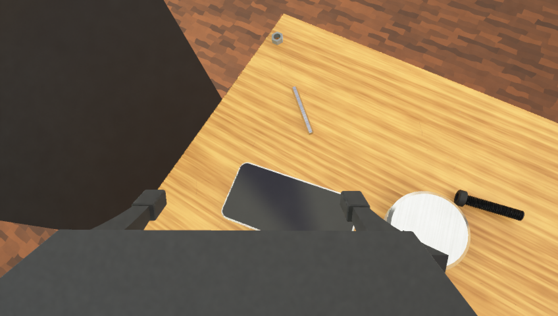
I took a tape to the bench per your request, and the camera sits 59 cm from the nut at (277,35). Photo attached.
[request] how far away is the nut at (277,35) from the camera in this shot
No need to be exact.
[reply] 59 cm
